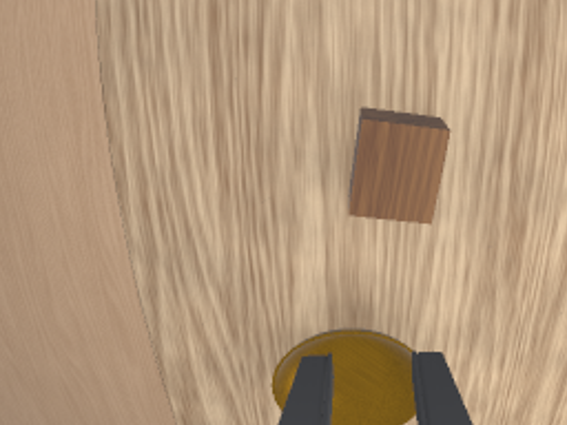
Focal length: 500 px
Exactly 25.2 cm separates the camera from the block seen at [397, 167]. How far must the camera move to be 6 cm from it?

19.2 cm

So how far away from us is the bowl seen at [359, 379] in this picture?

Roughly 35 cm

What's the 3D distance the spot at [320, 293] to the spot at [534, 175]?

Roughly 15.6 cm

